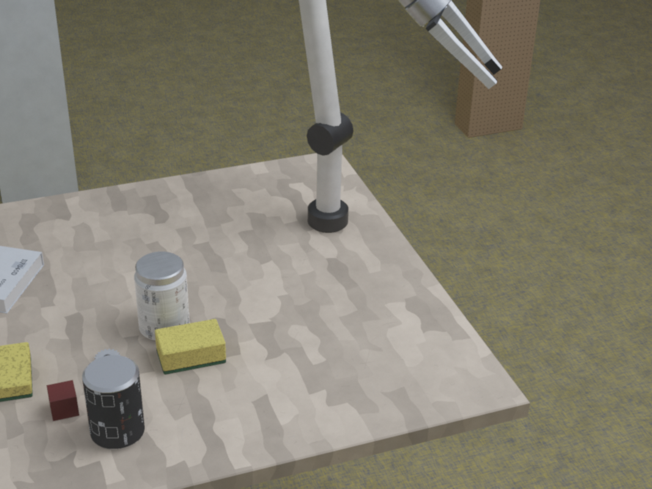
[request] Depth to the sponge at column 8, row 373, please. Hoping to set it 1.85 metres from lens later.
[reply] Approx. 1.51 metres
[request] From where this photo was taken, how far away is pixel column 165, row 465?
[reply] Approx. 1.41 metres
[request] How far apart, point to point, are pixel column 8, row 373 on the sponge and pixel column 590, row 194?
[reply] Approx. 2.33 metres
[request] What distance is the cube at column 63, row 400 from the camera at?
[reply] Approx. 1.46 metres
